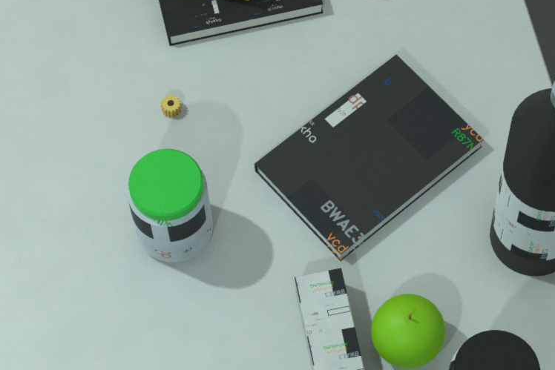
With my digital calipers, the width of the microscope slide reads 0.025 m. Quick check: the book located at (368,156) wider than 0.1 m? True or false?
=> True
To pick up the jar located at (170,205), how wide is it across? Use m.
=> 0.08 m
